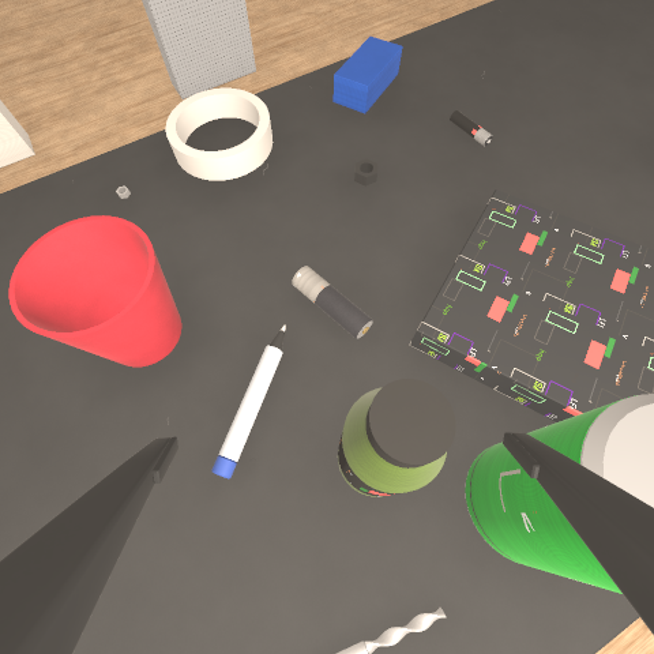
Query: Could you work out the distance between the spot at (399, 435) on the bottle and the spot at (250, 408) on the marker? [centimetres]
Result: 13.3 cm
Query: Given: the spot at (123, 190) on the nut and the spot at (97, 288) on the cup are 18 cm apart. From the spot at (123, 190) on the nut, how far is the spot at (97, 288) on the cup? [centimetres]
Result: 18 cm
